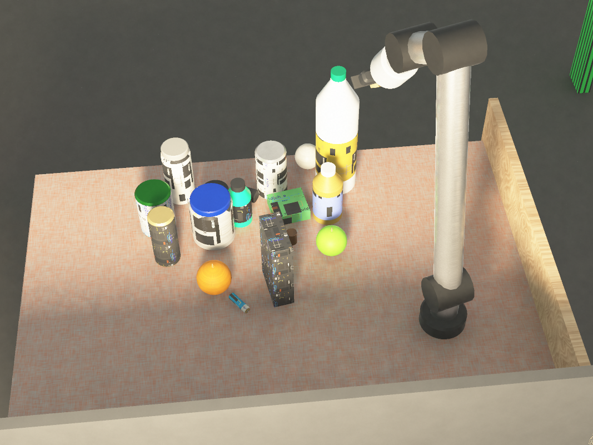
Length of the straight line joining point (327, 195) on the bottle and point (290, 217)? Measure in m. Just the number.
0.1
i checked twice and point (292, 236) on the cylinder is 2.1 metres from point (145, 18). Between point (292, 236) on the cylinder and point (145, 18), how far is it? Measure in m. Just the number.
2.1
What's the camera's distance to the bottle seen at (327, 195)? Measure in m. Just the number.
1.96
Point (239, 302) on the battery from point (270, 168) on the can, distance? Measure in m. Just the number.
0.3
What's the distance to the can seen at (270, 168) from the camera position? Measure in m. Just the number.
2
